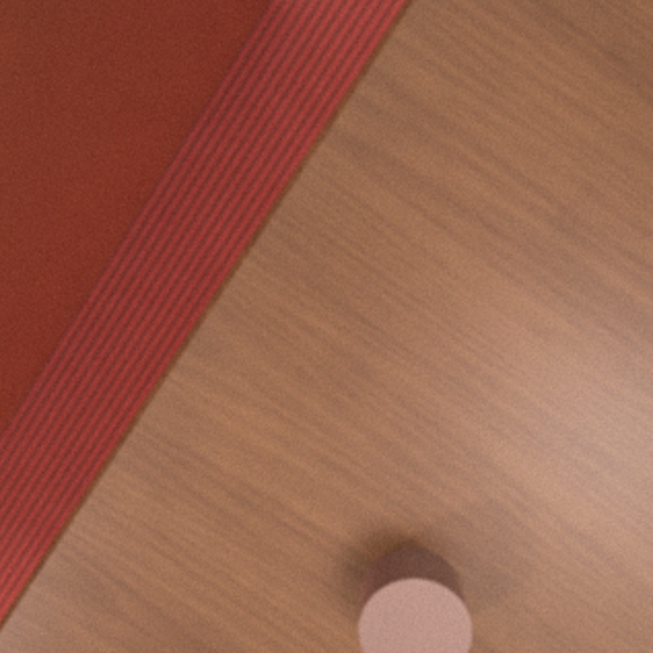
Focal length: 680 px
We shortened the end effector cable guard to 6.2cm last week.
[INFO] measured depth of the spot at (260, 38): 108.5cm.
